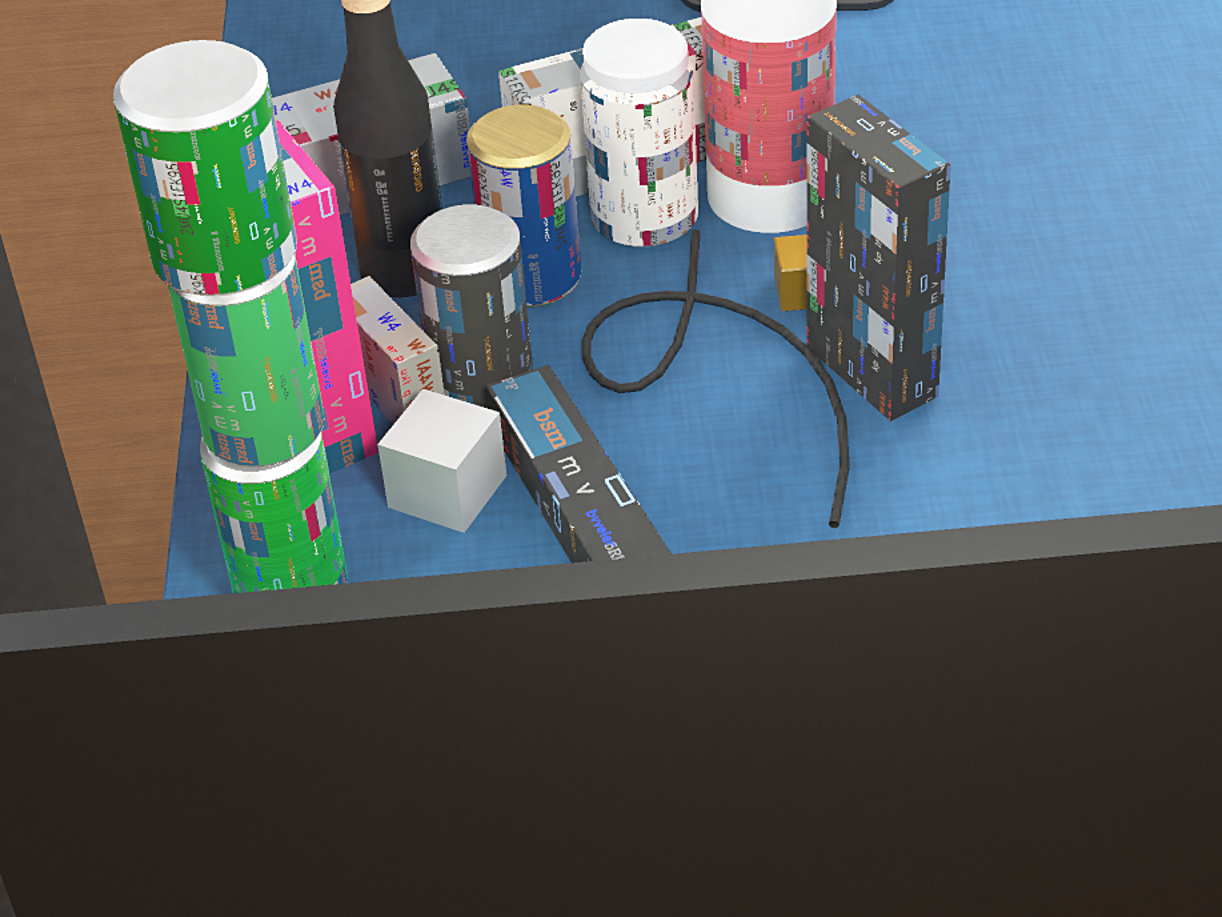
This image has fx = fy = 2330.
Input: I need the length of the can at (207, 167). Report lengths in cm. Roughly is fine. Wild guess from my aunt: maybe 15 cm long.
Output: 13
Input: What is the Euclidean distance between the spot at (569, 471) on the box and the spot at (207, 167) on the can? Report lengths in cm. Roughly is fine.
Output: 34
